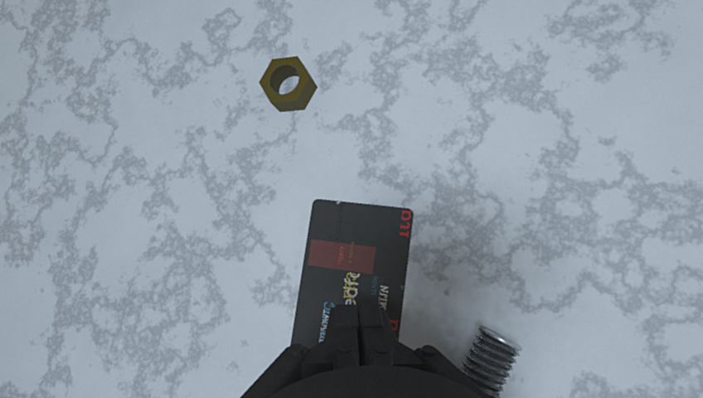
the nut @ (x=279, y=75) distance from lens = 24.8 cm
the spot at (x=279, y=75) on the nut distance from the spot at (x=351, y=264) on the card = 11.2 cm
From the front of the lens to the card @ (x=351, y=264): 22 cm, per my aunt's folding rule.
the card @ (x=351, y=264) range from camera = 22 cm
